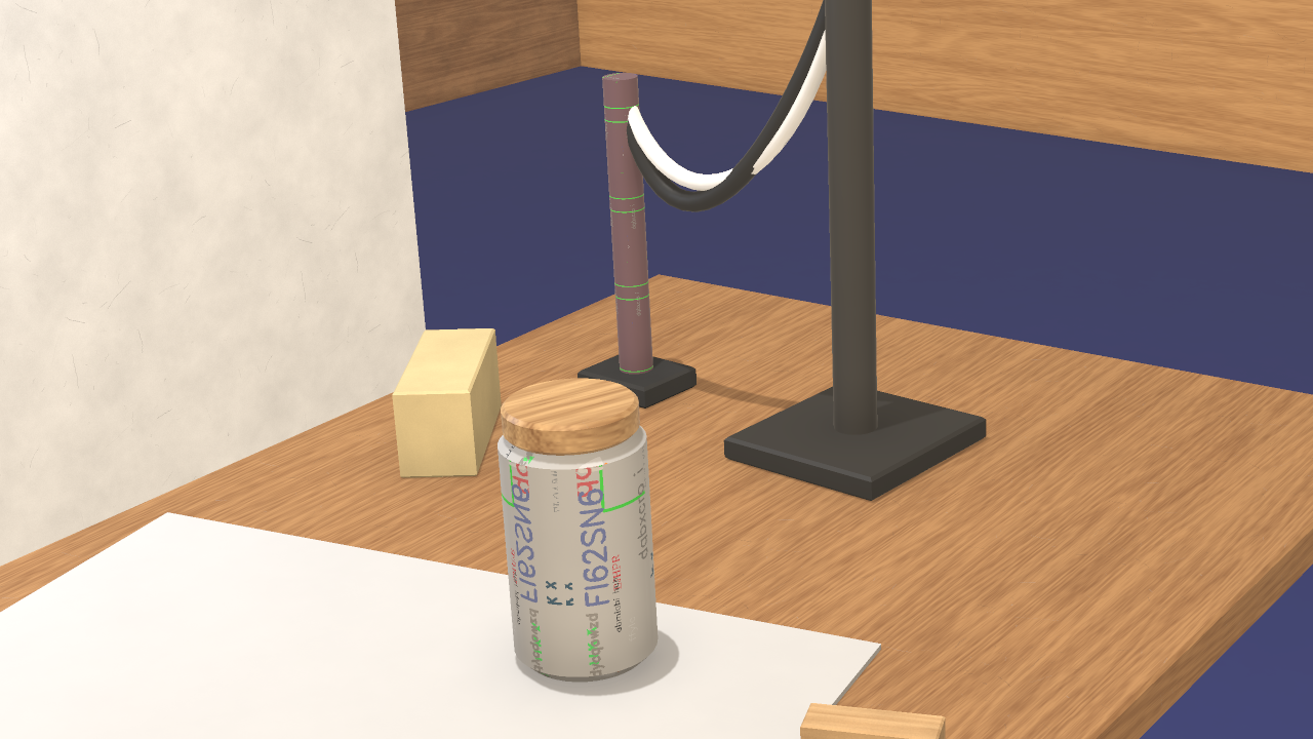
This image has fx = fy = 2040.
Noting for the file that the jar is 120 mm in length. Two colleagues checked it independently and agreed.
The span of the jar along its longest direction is 120 mm.
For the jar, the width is 57 mm.
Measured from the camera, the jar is 786 mm away.
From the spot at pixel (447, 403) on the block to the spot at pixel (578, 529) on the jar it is 239 mm.
